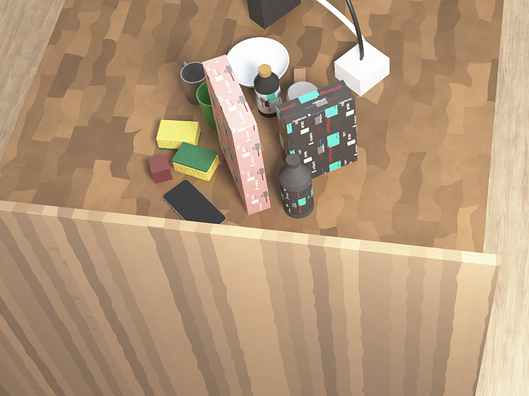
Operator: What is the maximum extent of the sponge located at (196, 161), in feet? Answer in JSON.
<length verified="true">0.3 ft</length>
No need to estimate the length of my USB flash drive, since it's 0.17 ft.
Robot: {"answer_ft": 0.3}
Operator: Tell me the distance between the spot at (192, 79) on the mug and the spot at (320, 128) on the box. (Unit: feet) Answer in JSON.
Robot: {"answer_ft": 1.4}
